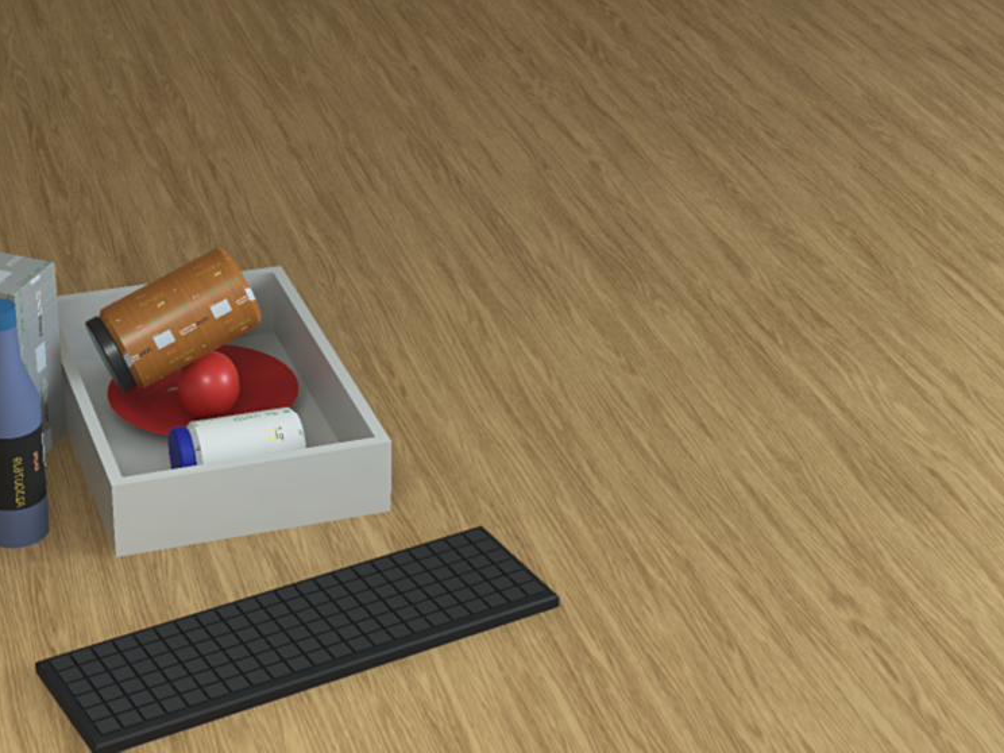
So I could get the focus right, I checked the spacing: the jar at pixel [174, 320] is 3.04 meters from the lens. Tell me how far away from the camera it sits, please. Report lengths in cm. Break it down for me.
Depth ≈ 304.0 cm (from the question)
There's nothing to calculate: the depth is 304.0 cm.
